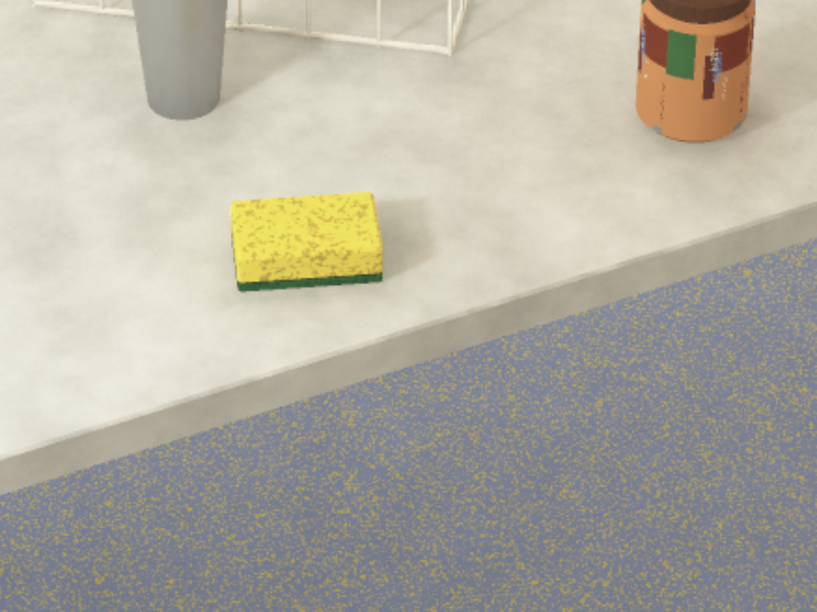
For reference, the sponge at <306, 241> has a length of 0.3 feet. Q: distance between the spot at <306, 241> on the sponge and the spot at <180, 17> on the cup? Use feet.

I get 0.6 feet.

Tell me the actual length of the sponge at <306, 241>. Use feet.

0.3 feet.

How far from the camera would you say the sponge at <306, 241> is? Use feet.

It's 6.8 feet away.

